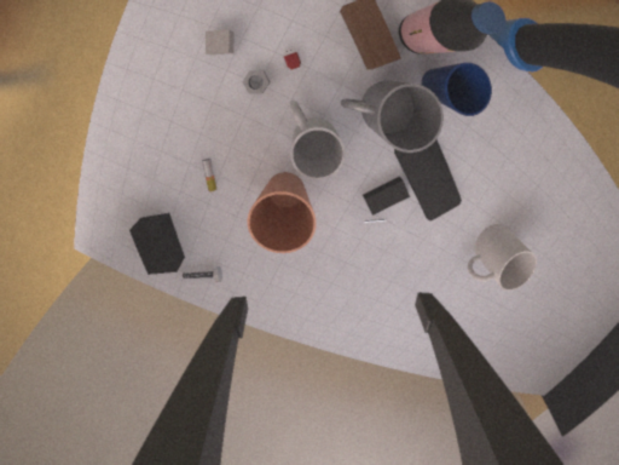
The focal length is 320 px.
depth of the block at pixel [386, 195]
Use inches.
About 18.5 in.

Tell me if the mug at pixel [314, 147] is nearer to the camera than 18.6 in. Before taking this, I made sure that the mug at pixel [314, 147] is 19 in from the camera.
Nope

